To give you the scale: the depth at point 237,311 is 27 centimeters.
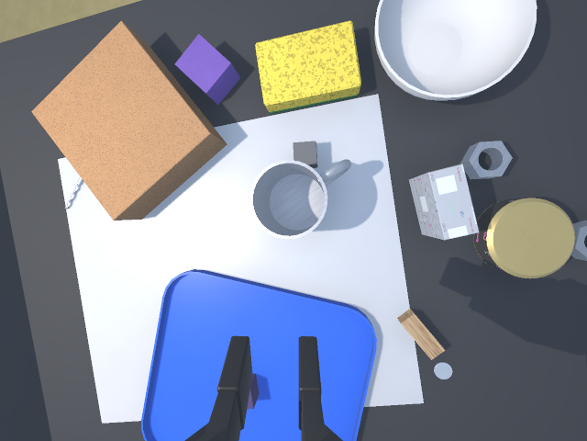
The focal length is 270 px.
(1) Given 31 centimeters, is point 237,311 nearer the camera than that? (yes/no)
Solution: Yes
